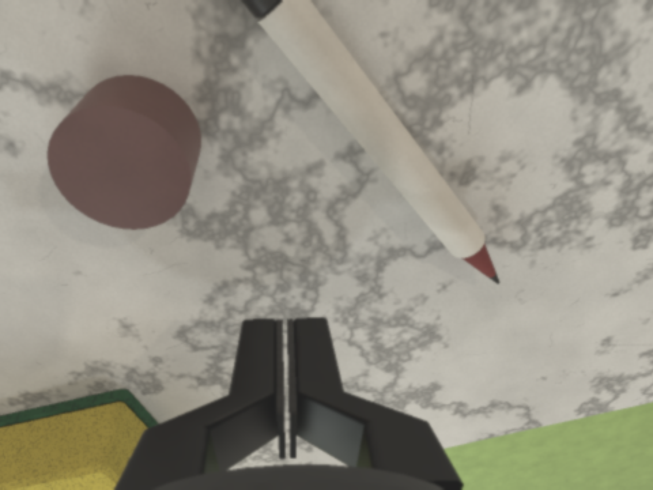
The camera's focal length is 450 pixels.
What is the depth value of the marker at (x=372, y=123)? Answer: I'd estimate 11.7 centimeters.
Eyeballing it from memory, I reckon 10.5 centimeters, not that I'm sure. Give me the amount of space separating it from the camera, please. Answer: It's 11.7 centimeters away.
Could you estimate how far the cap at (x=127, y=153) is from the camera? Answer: Around 10.4 centimeters.
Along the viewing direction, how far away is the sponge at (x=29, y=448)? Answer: Maybe 17.9 centimeters.
